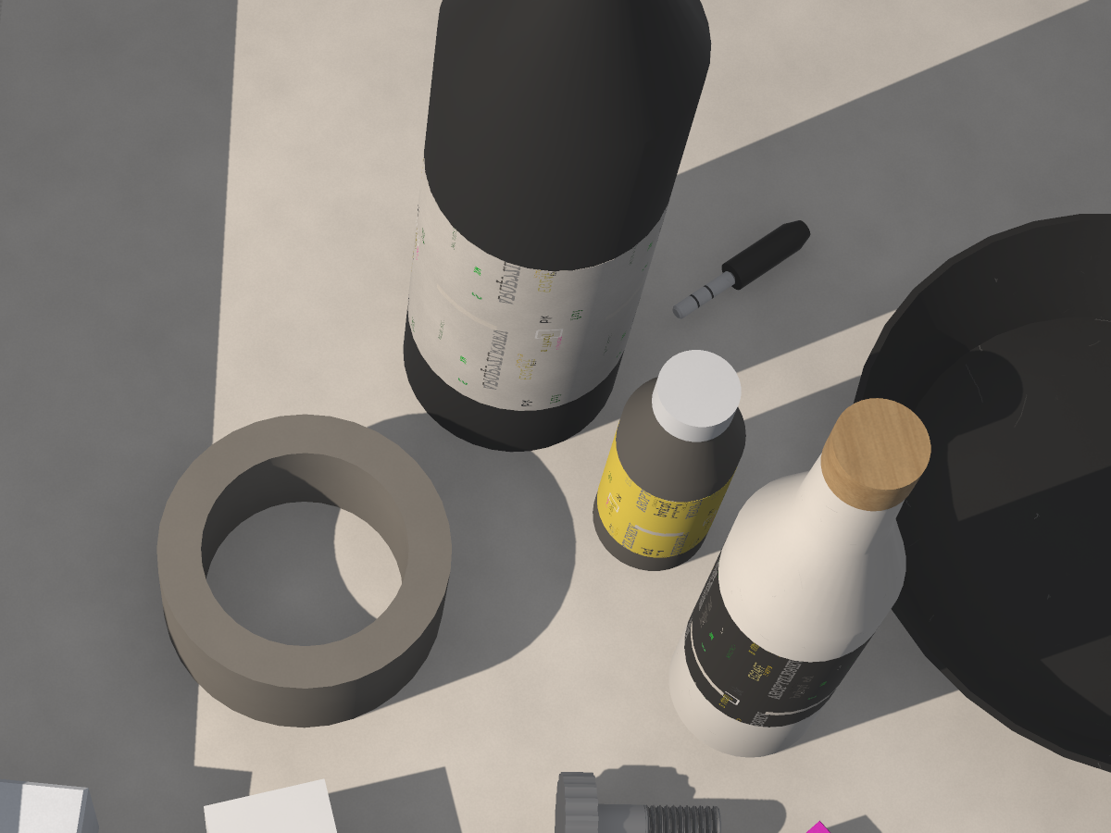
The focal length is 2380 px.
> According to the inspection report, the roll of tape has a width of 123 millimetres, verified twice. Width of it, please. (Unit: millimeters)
123 millimetres
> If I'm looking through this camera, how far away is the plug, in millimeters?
1140 millimetres
